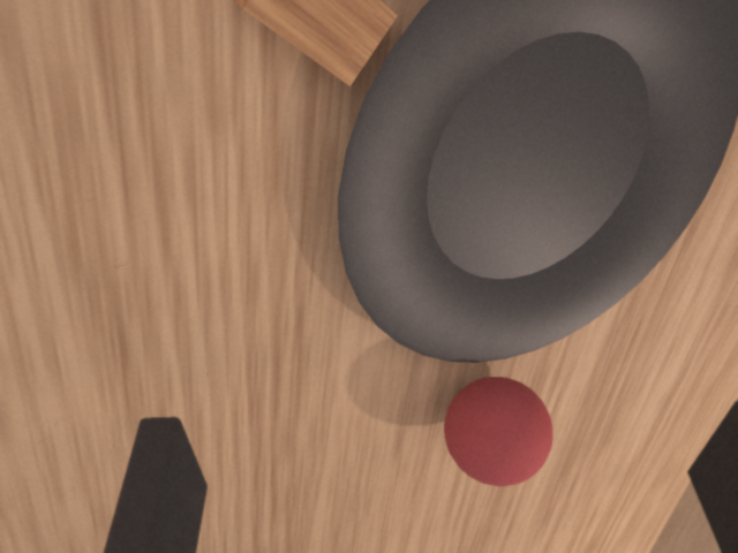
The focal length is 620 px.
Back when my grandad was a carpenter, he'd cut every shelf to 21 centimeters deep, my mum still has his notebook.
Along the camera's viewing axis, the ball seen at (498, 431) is 30 centimeters out.
